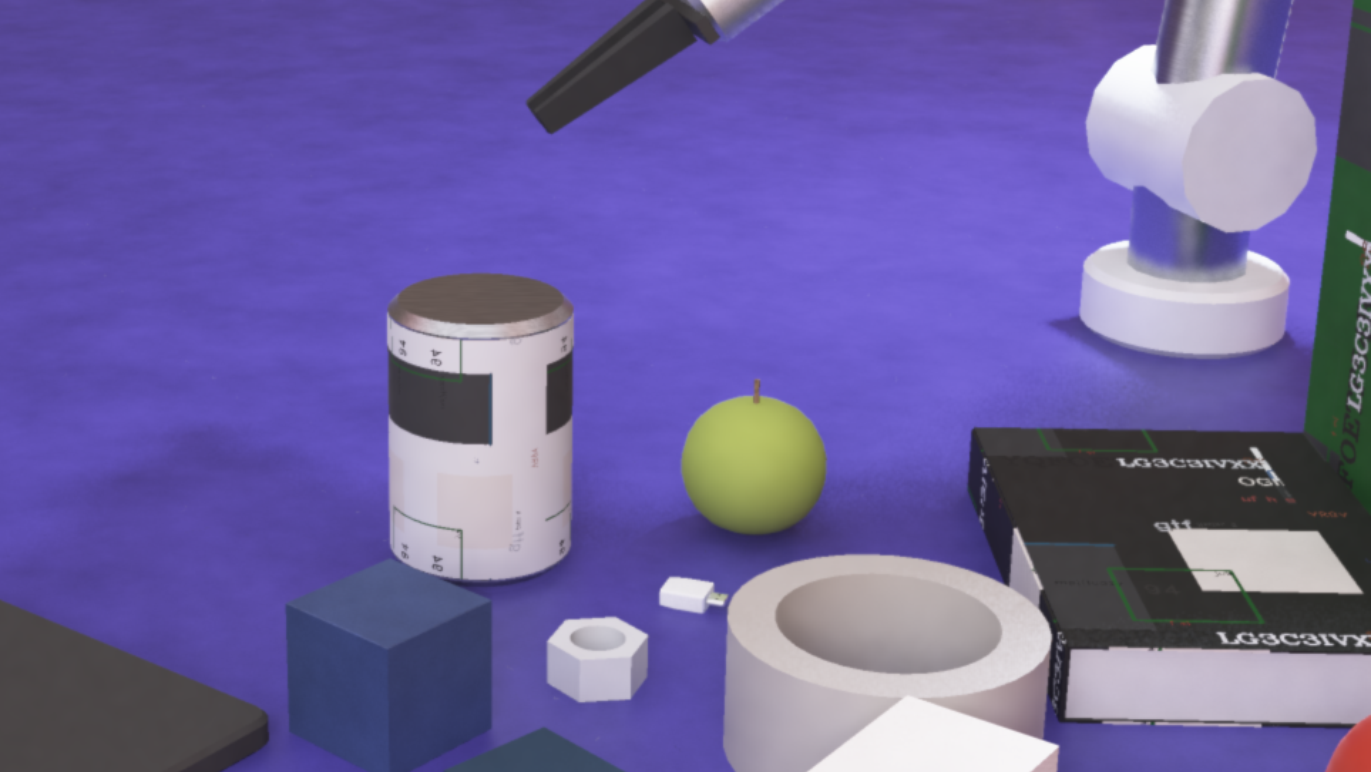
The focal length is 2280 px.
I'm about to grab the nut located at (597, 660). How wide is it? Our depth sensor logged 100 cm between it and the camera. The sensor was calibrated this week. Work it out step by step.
Depth = 100.0 cm (as stated)
Opposite edges: (547, 659), (647, 659)
Apparent span = 647 − 547 = 100 px
Physical span = depth × apparent span ÷ focal length = 100.0 × 100 ÷ 2280 = 4.4 cm
